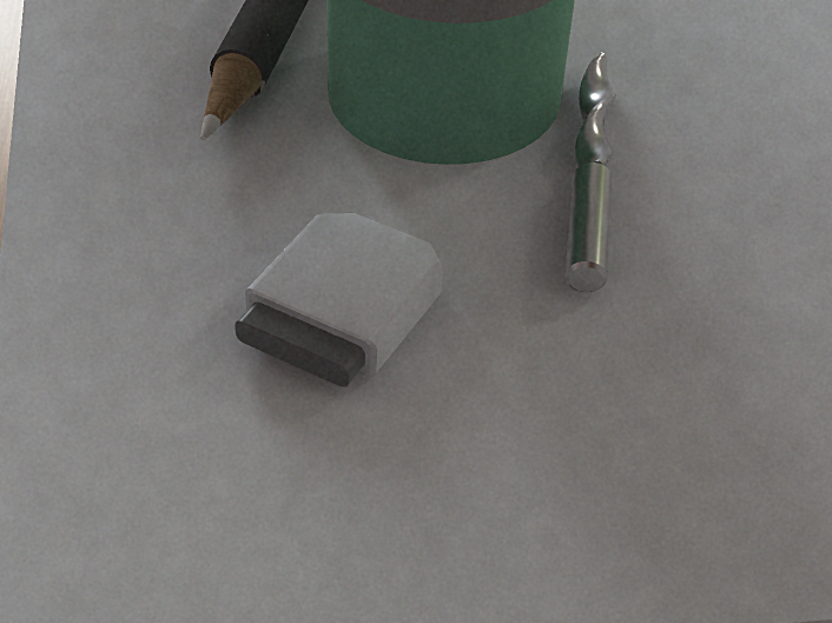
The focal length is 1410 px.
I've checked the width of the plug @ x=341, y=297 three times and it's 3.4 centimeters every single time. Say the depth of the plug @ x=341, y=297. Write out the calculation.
Actual size = 3.4 cm (from the question)
Edge pixels: (271, 263), (413, 327)
Size in the image = sqrt((413 - 271)^2 + (327 - 263)^2) = 156 px
Distance from the camera = focal length * actual size / size in the image = 1410 * 3.4 / 156 = 30.7 cm
